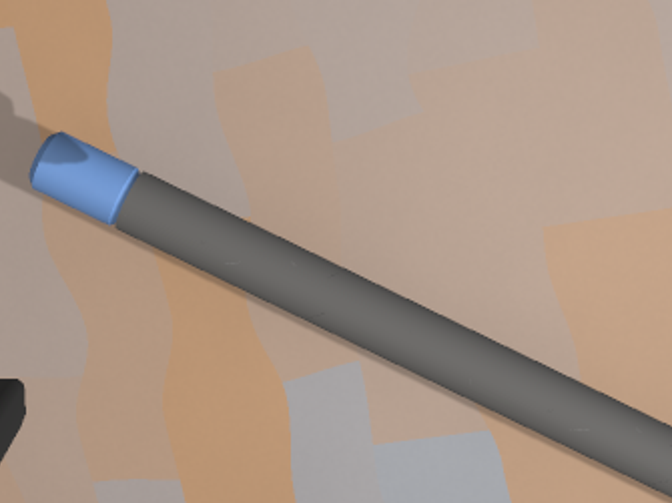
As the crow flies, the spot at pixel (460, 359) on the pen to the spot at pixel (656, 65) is 1.8 inches.
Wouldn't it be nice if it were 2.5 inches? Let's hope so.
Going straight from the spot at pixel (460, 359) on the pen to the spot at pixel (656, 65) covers 1.8 inches.
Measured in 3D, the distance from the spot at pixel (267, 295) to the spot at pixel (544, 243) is 1.5 inches.
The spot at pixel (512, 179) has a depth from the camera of 6.7 inches.
